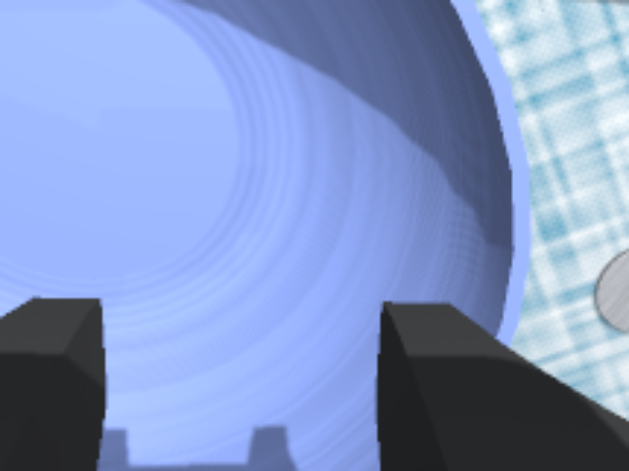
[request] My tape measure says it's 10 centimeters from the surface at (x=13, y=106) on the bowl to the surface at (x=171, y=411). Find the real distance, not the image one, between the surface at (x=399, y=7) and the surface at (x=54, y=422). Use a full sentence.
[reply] In the real scene, the surface at (x=399, y=7) and the surface at (x=54, y=422) are separated by 15.5 centimeters, point to point.
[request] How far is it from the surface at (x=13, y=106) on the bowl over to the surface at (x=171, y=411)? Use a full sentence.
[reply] The direct distance between the surface at (x=13, y=106) on the bowl and the surface at (x=171, y=411) works out to 10 centimeters.
